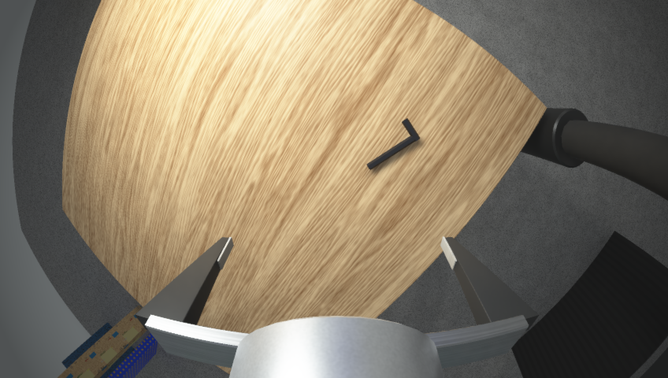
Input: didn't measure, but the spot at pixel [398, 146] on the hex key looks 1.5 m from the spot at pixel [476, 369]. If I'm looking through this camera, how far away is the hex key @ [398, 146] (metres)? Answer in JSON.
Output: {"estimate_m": 0.337}
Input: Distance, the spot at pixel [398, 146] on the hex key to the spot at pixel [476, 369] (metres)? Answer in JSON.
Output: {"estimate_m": 1.599}
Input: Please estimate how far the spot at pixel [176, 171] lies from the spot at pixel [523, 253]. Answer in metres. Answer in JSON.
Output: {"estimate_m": 1.278}
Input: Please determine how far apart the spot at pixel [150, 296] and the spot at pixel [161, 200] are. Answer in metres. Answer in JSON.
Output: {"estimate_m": 0.326}
